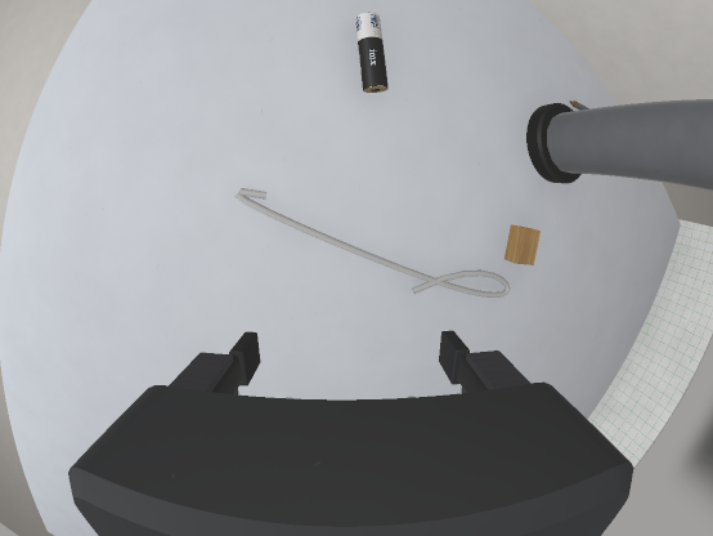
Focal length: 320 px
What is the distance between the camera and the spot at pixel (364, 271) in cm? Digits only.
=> 27.9
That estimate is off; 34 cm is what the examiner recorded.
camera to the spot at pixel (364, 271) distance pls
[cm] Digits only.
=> 34
